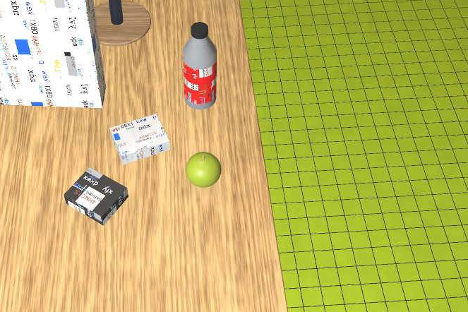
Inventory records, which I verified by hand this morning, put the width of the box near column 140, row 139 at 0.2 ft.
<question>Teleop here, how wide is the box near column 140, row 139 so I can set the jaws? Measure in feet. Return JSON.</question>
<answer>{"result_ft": 0.2}</answer>
